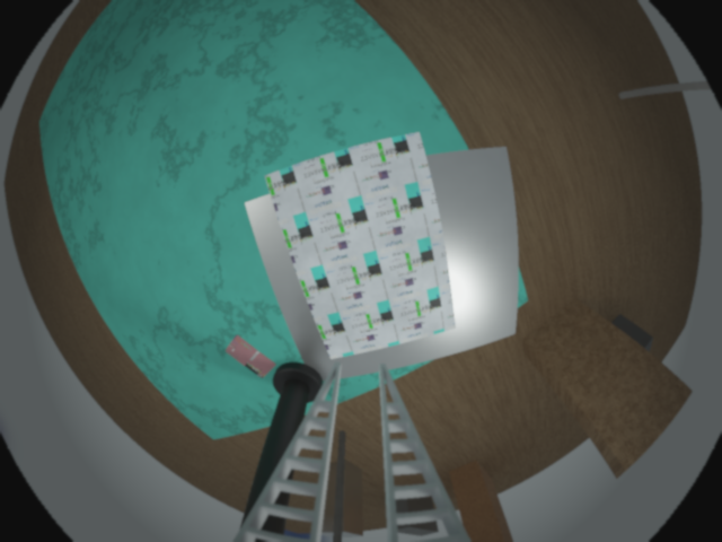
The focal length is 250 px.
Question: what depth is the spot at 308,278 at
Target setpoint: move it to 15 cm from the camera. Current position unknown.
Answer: 33.9 cm

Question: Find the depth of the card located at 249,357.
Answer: 38.6 cm

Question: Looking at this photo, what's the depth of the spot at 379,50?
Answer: 23.5 cm

